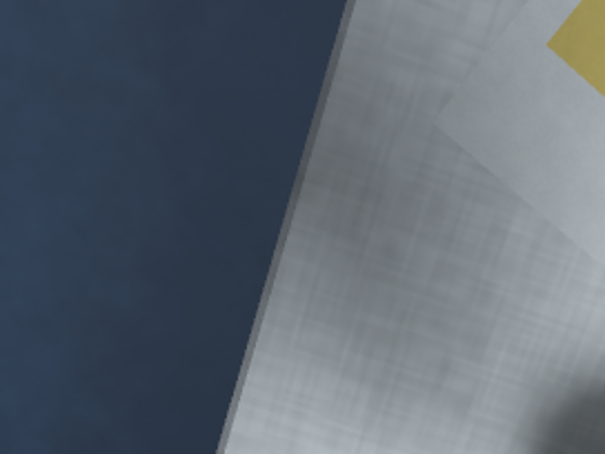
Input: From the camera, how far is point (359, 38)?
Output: Close to 15.9 cm.
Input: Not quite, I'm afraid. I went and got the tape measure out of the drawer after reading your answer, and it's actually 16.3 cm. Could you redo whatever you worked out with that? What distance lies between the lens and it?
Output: Using the given value, 16.3 cm.
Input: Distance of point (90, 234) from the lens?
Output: 91.5 cm.
